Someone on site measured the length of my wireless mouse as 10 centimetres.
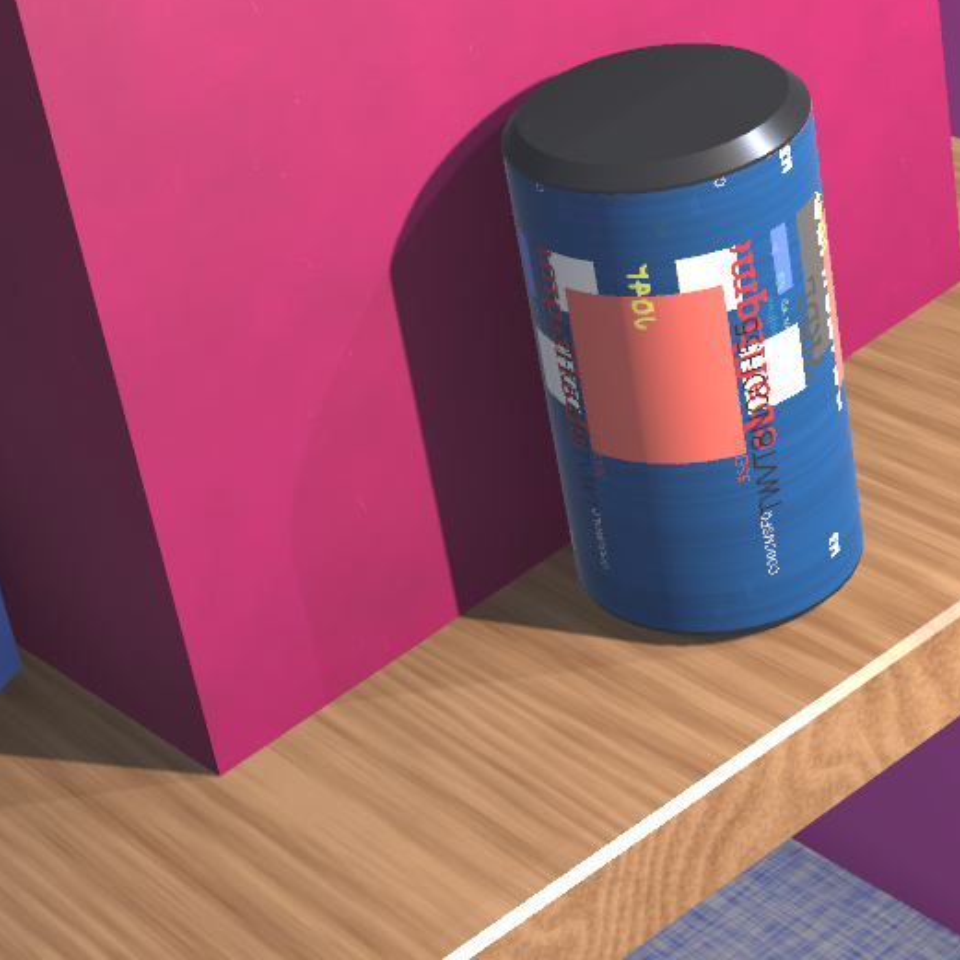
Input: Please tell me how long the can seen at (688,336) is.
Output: ~13.4 centimetres
